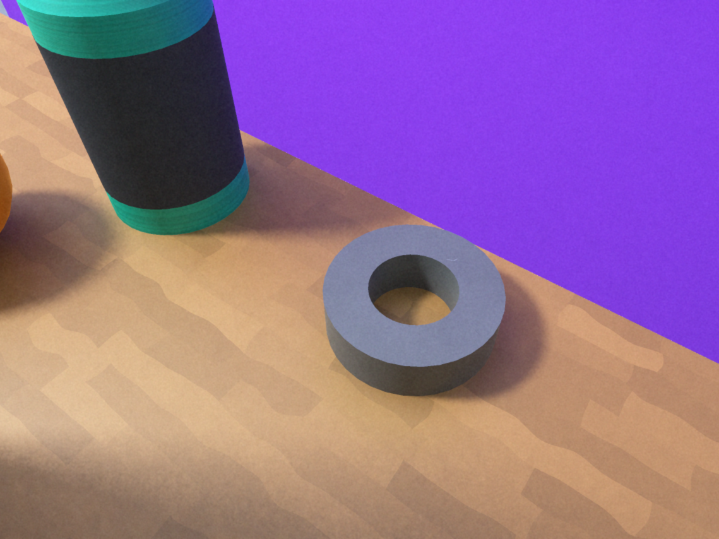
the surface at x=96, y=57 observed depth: 180 mm
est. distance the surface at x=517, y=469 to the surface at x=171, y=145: 165 mm
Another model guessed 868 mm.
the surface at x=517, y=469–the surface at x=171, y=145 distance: 165 mm
